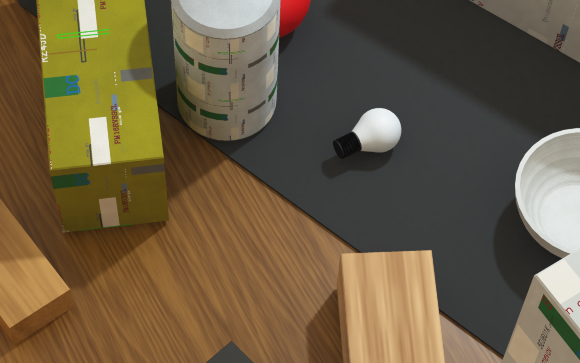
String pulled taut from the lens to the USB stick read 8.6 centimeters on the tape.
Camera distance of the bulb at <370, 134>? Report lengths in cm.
Close to 96.7 centimeters.

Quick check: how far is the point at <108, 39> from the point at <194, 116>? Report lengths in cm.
Just about 8 centimeters.

